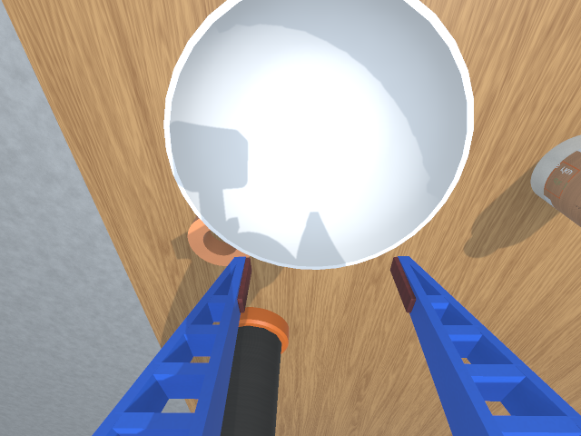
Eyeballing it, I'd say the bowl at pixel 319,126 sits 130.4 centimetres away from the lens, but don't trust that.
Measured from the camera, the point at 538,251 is 25.9 centimetres away.
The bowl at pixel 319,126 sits 20 centimetres from the camera.
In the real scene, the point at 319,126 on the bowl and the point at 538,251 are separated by 24.4 centimetres, point to point.
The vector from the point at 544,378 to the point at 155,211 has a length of 56 centimetres.
